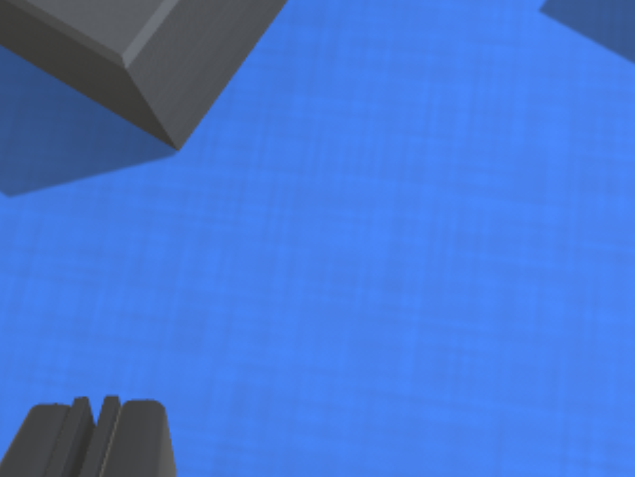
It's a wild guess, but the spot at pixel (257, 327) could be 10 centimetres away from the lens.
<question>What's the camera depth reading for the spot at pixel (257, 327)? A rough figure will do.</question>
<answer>13 centimetres</answer>
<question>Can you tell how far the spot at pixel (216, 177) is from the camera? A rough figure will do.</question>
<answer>14 centimetres</answer>
